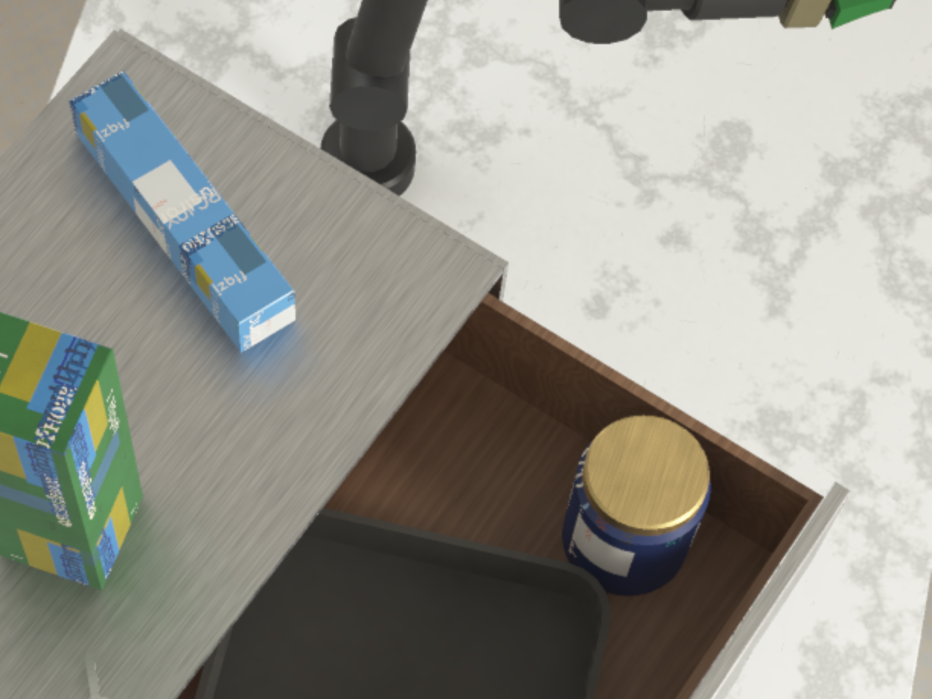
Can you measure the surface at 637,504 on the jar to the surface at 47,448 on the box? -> 40.8 centimetres
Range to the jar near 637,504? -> 134.7 centimetres
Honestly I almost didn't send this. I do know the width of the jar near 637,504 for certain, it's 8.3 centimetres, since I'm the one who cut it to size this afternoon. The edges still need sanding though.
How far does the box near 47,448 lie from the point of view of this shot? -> 111.9 centimetres
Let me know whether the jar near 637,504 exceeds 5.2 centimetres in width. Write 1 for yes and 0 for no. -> 1
